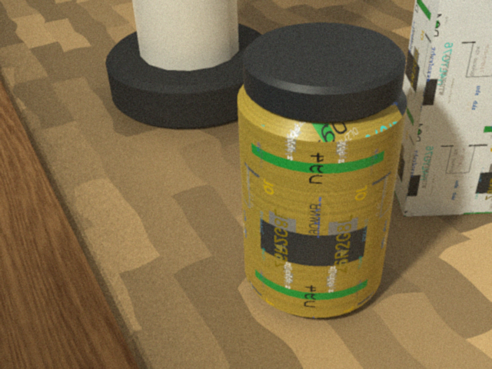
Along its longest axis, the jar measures 13.2 centimeters.
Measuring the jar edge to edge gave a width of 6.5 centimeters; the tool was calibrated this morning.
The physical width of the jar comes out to 6.5 centimeters.
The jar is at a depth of 22.3 centimeters.
